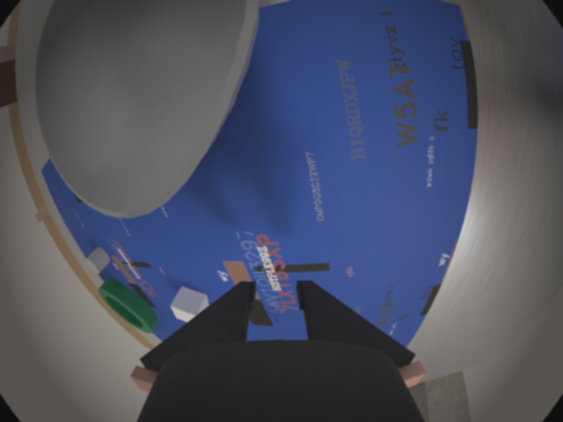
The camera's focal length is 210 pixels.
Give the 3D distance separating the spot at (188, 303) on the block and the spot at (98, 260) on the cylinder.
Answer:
13.7 cm.
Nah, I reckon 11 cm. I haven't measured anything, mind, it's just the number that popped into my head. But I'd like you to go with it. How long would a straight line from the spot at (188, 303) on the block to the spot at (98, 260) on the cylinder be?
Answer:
13.7 cm.
